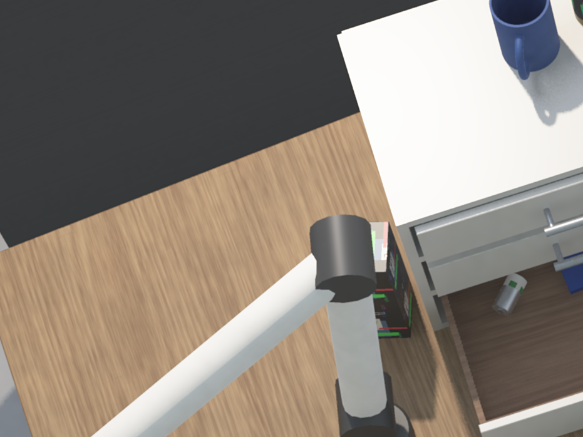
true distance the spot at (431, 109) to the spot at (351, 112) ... 1 m.
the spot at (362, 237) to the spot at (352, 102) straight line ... 1.3 m.
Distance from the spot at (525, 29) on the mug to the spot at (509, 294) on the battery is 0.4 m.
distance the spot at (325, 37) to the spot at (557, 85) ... 0.8 m.
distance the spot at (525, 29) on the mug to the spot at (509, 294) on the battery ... 0.4 m.
